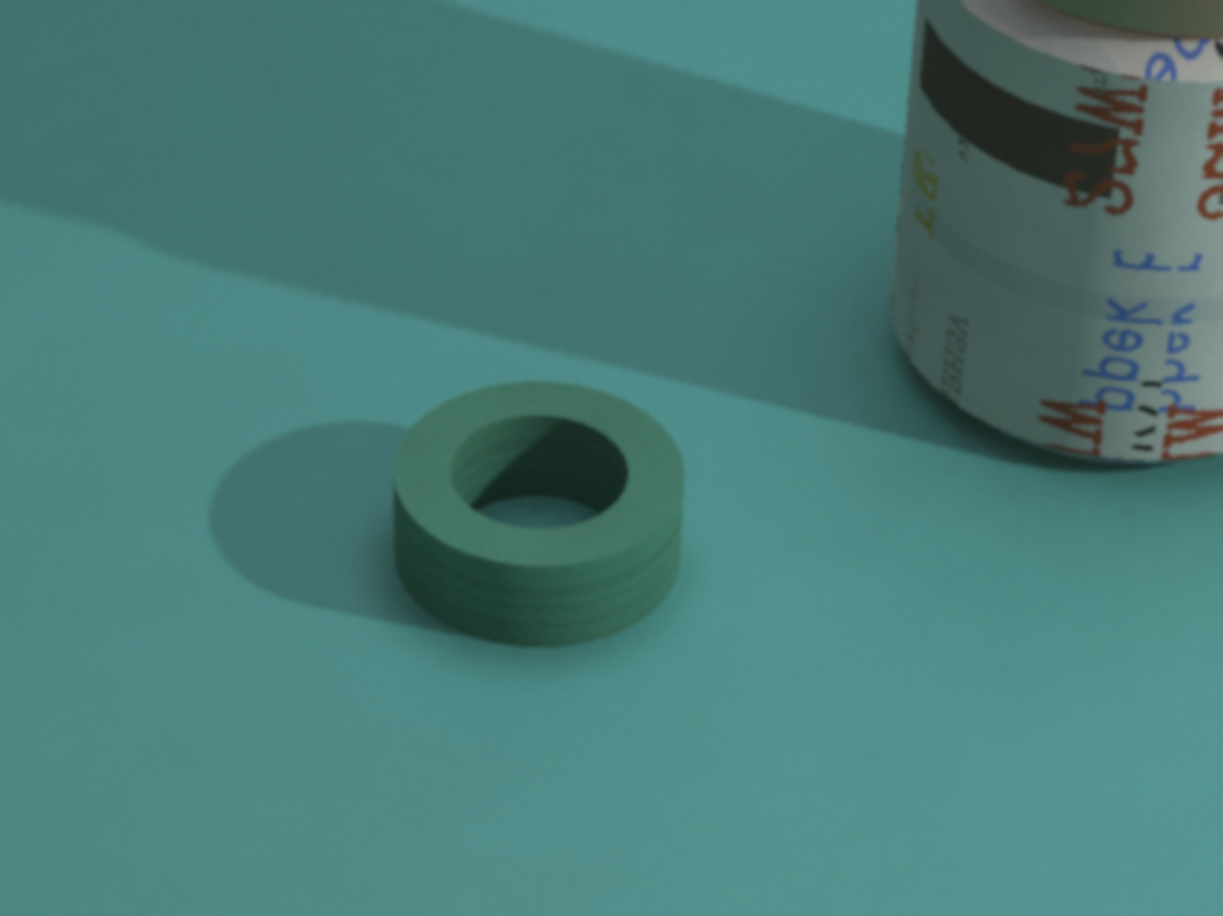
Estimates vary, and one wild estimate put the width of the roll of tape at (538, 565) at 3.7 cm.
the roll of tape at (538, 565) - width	5 cm
